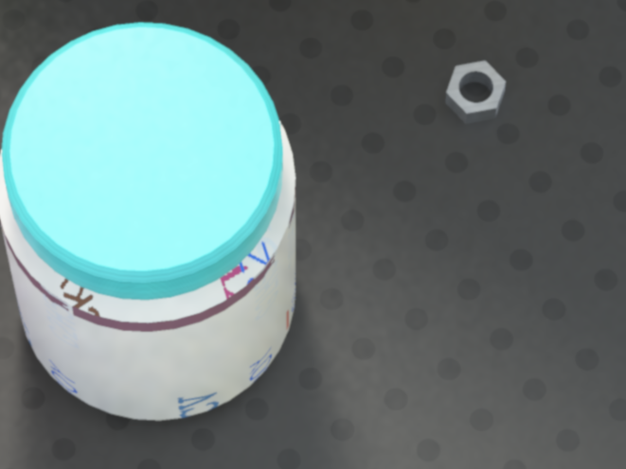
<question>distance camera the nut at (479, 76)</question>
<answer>0.886m from the camera.</answer>
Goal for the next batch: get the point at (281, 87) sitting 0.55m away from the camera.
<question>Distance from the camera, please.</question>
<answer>About 0.889m.</answer>
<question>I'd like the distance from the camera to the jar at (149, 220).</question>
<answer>Close to 0.775m.</answer>
